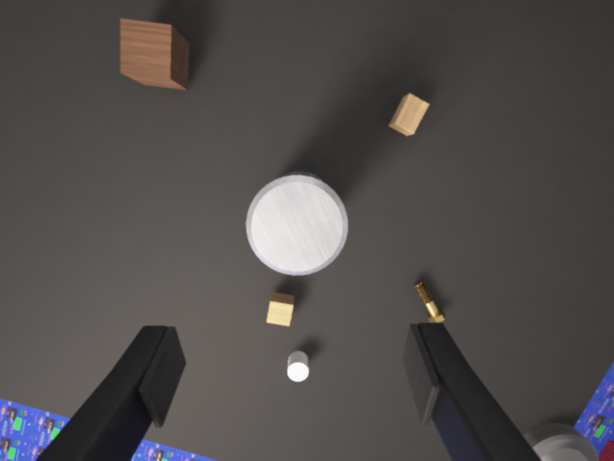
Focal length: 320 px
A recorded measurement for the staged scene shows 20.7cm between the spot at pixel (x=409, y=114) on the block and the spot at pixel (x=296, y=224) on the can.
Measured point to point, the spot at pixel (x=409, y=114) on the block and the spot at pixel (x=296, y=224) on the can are 20.7cm apart.
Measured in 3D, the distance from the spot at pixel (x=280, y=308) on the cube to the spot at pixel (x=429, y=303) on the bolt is 19.5cm.
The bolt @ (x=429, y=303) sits 42.2cm from the camera.
